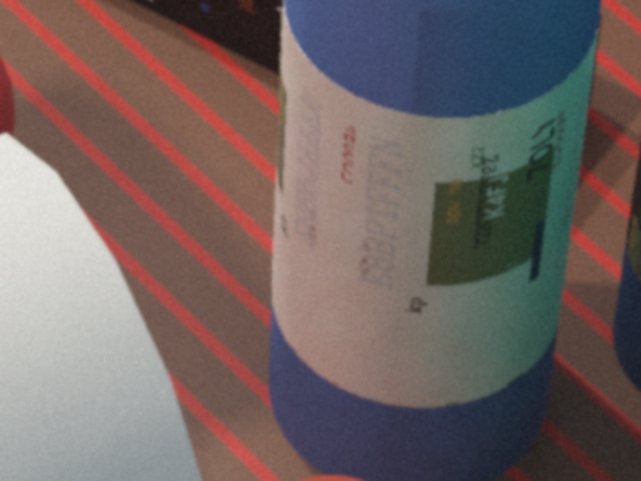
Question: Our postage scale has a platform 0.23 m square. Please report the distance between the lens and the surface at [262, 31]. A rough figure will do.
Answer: 1.06 m

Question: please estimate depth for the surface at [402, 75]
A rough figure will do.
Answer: 0.85 m

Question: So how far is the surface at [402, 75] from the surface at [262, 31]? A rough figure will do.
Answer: 0.21 m

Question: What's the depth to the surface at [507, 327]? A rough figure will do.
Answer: 0.93 m

